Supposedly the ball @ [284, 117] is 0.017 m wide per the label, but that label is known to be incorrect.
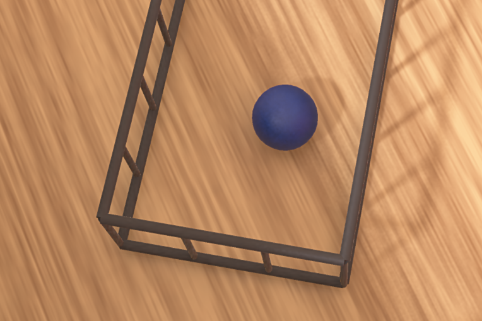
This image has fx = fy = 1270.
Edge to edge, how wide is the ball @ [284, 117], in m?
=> 0.042
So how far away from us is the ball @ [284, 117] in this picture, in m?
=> 0.802
